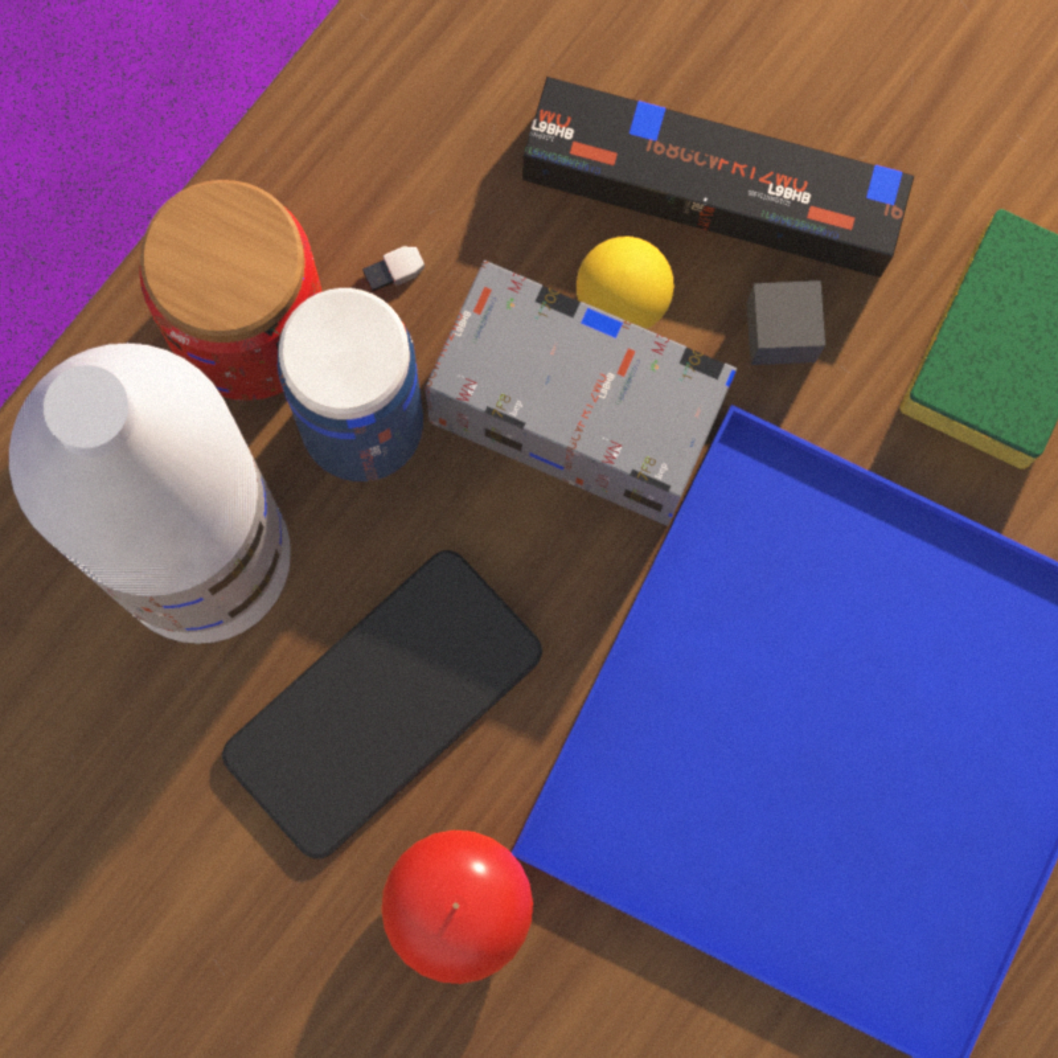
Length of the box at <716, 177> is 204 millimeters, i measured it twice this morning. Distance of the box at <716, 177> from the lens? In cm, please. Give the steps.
Actual size ≈ 20.4 cm (your figure)
Endpoints: (532, 127), (900, 227)
Apparent size = √((900 − 532)² + (227 − 127)²) = 381 px
Focal length ≈ 2200 px
Depth = focal length × actual size ÷ apparent size = 2200 × 20.4 ÷ 381 = 117.8 cm
